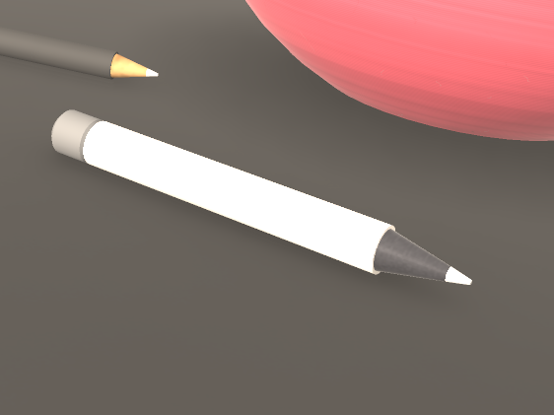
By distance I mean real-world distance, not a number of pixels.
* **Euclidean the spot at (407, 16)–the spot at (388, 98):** 3.8 centimeters.
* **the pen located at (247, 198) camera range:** 21 centimeters.
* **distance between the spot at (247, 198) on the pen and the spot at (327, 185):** 3.8 centimeters.
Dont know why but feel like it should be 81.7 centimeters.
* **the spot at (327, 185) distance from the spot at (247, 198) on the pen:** 3.8 centimeters.
